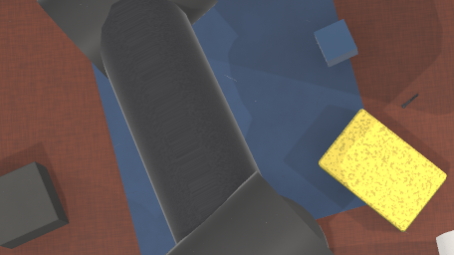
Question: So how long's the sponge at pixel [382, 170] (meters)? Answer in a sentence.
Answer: The longest visible dimension of the sponge at pixel [382, 170] is 0.11 m.

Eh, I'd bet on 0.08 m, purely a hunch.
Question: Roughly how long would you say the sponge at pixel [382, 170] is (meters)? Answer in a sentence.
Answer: The true length of the sponge at pixel [382, 170], not its pixel size, is 0.11 m.

